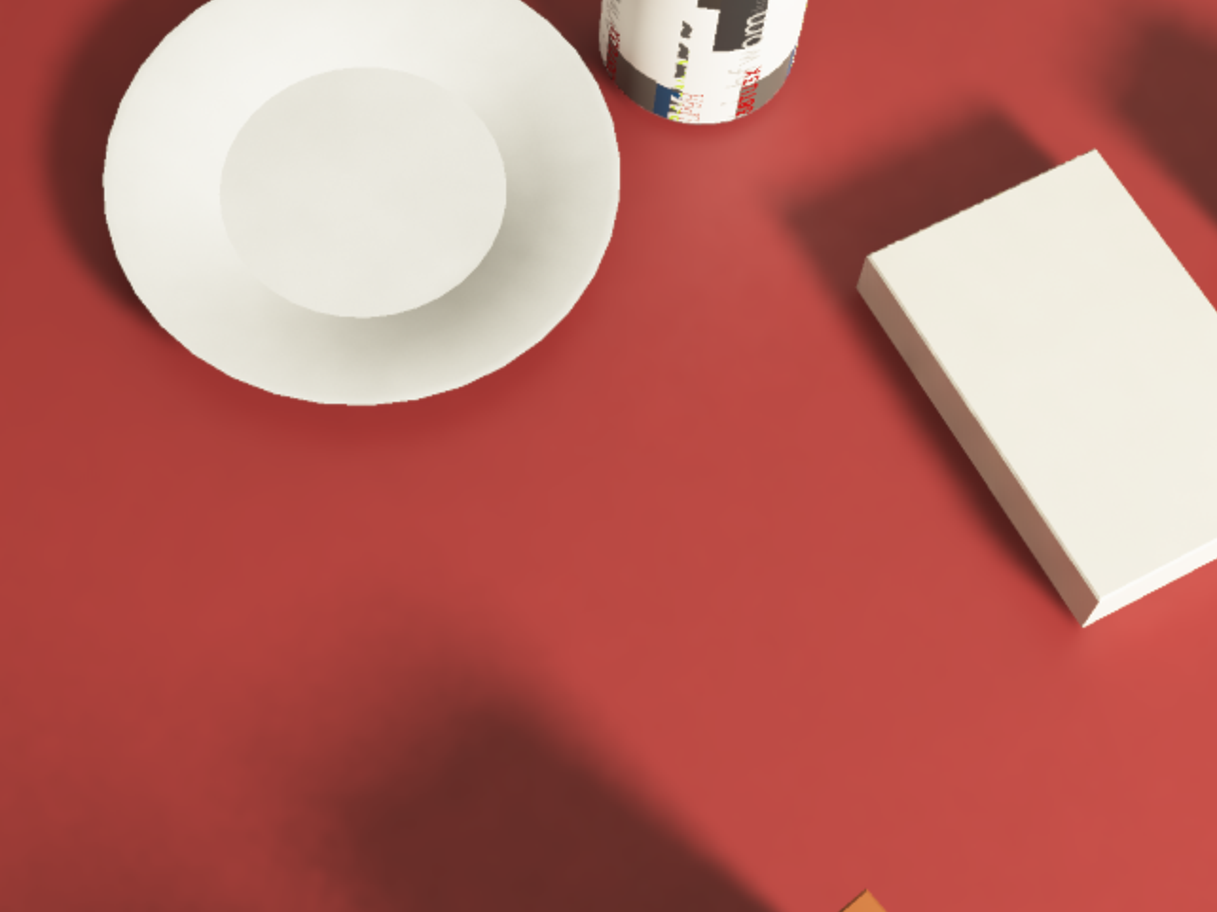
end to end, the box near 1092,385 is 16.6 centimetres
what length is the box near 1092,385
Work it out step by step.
Actual span = 16.6 cm (as stated)
No estimate is needed, so the answer is 16.6 cm.
